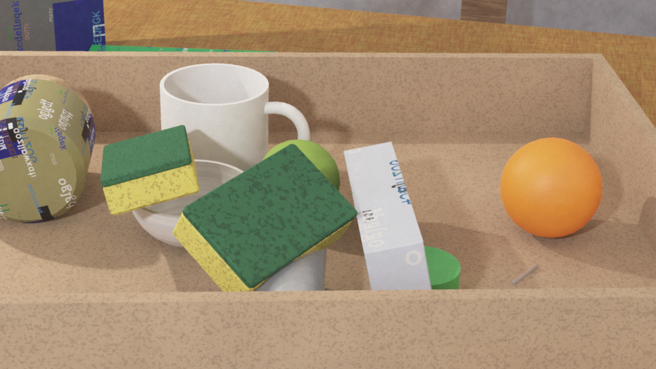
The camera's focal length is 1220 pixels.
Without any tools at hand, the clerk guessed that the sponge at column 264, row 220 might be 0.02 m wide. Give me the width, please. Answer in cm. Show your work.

Distance from the camera ≈ 77.9 cm
Edges: (237, 175), (289, 263)
Size in pixels = √((289 - 237)² + (263 - 175)²) = 102 px
Actual size = distance from the camera × size in pixels / focal length = 77.9 × 102 / 1220 = 6.5 cm
